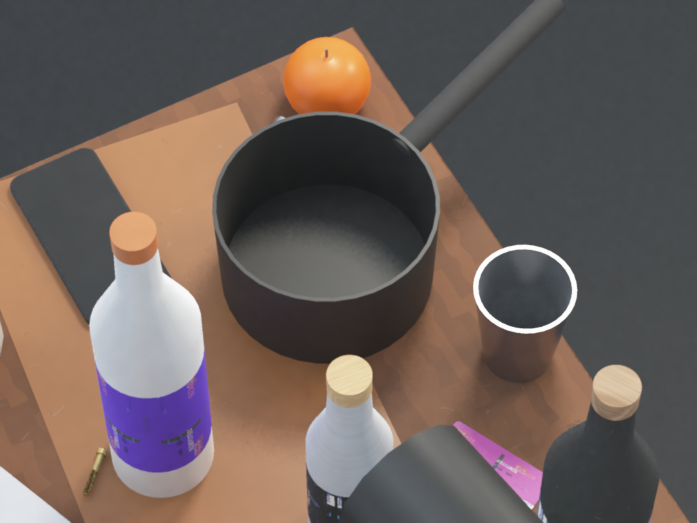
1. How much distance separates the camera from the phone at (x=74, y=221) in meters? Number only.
1.95
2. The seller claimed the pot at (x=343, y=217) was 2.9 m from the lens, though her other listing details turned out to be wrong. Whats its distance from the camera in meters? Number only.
1.95
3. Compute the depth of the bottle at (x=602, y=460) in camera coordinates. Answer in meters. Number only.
1.58
